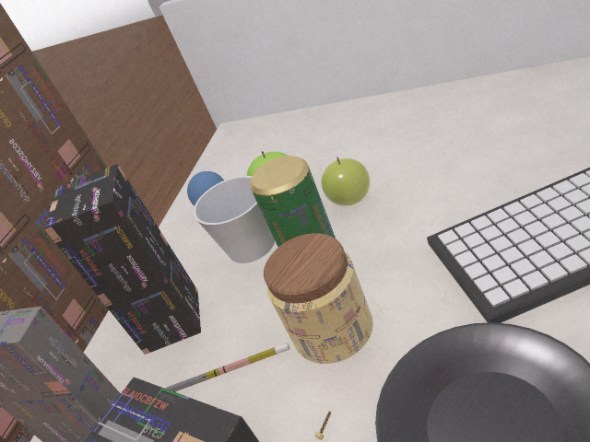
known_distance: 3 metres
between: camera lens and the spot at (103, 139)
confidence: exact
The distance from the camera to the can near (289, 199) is 0.5 metres.
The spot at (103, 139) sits 3 metres from the camera.
